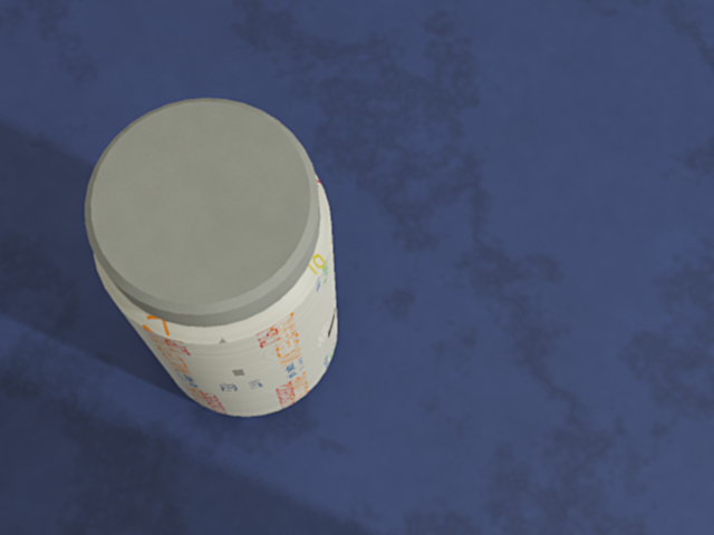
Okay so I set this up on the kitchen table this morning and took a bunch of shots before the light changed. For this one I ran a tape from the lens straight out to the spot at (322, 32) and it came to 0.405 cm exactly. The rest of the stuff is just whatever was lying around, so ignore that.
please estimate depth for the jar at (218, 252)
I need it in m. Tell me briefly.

Estimated at 0.244 metres.

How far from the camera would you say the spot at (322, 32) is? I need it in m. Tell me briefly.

About 0.405 metres, going by the photo. Is 0.405 cm a typo?

